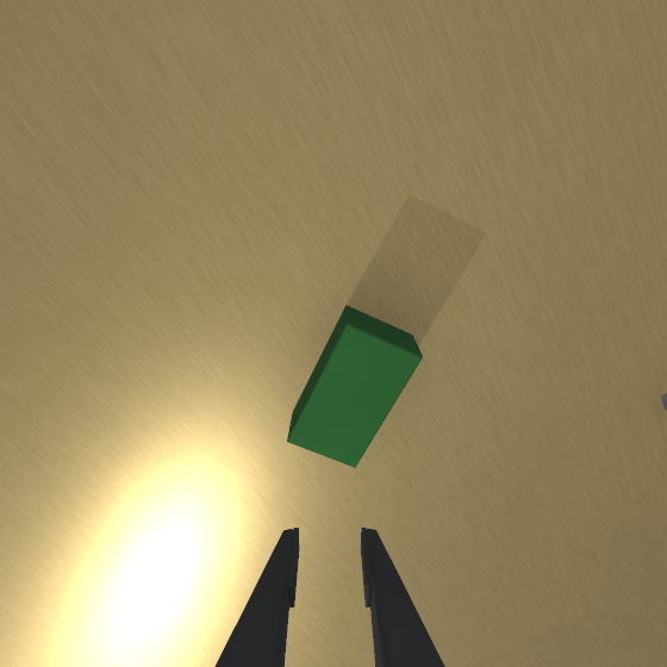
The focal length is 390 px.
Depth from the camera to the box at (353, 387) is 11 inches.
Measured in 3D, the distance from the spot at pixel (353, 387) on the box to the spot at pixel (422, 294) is 3.5 inches.
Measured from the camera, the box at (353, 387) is 11 inches away.
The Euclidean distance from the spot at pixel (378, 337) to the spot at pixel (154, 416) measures 8.4 inches.
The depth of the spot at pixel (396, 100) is 9.8 inches.
